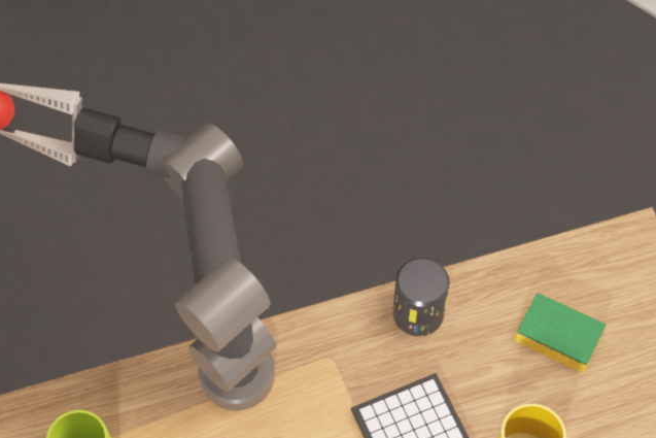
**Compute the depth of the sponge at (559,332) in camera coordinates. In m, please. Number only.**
1.8

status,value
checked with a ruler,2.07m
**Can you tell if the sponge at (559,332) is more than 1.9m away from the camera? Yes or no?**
Yes.

